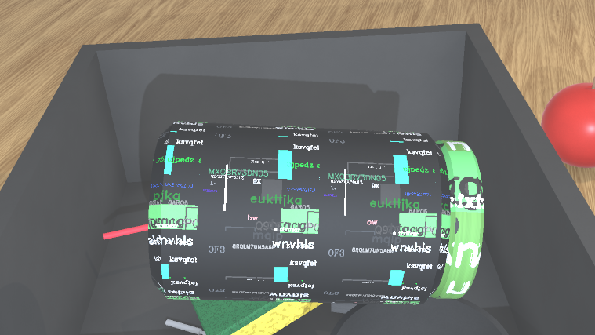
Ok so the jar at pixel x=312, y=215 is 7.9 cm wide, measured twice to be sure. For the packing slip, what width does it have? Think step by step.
Physical size ≈ 7.9 cm (your figure)
Answer: 7.9 cm
